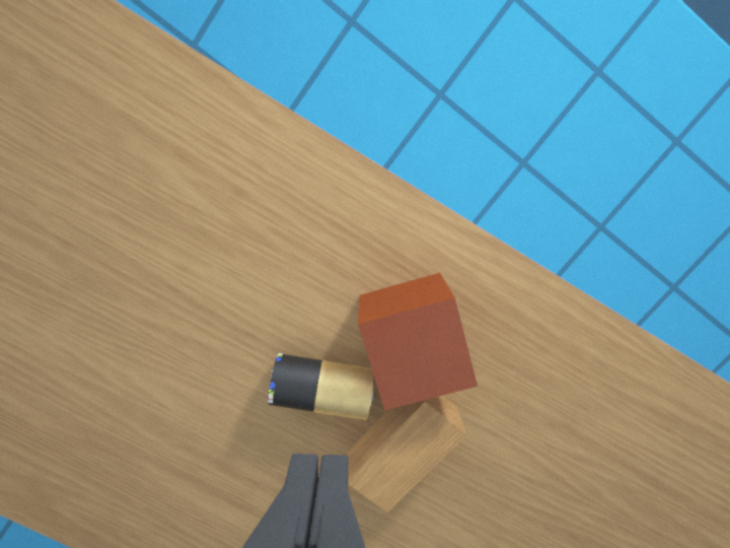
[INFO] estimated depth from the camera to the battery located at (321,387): 0.24 m
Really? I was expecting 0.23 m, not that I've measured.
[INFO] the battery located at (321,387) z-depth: 0.24 m
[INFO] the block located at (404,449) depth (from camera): 0.24 m
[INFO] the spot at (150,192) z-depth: 0.24 m
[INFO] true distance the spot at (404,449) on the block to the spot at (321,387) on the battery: 0.05 m
